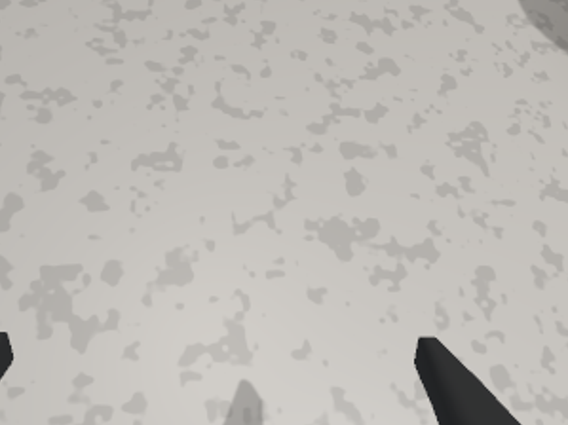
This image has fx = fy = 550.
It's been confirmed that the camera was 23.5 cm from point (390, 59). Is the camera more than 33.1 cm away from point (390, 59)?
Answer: no
